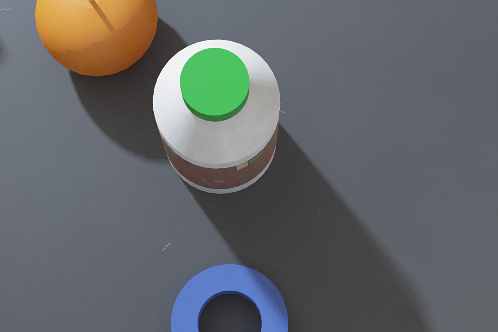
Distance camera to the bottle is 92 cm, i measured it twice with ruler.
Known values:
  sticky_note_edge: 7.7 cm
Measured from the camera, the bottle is 92 cm away.
